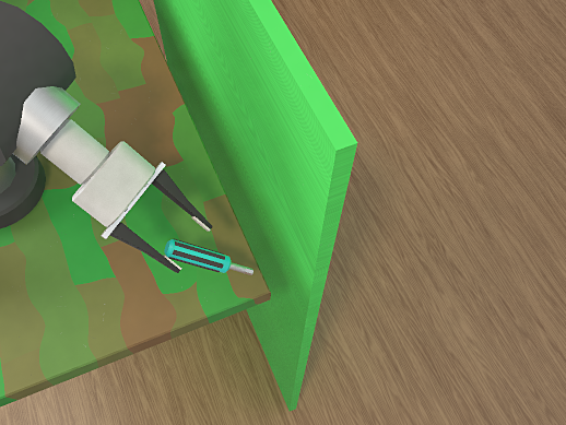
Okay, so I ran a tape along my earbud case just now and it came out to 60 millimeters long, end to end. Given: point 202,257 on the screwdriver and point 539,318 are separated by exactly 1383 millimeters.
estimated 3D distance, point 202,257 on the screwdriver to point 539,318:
1383 millimeters.
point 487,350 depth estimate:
1629 millimeters.
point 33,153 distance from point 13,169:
248 millimeters.
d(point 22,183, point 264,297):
360 millimeters.
